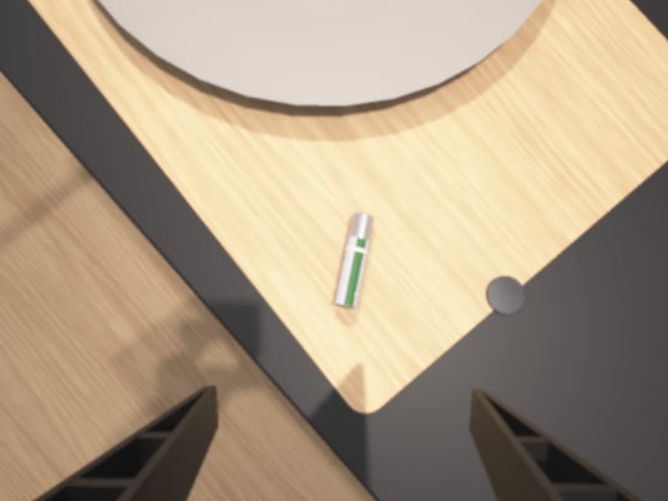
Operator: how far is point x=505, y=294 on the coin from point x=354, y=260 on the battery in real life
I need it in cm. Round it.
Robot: 7
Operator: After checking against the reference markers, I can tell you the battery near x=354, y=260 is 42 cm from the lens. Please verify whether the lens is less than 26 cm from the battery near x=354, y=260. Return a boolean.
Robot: False
